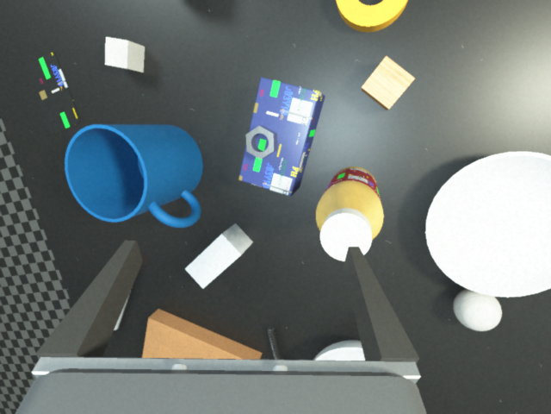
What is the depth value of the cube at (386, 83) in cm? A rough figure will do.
27 centimeters.
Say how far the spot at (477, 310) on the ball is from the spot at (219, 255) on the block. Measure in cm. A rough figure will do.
26 centimeters.
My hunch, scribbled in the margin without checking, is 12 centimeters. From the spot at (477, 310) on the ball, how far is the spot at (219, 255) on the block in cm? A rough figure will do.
26 centimeters.
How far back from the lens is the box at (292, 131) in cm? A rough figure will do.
29 centimeters.
